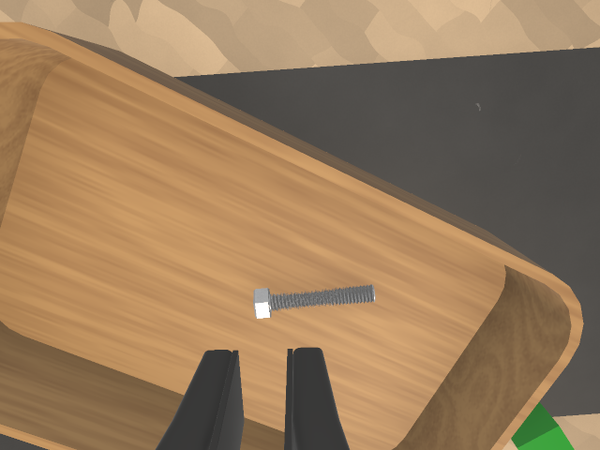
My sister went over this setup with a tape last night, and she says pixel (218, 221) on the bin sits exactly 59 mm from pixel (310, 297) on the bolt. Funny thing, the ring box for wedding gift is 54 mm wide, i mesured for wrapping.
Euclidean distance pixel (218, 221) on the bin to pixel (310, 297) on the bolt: 59 mm
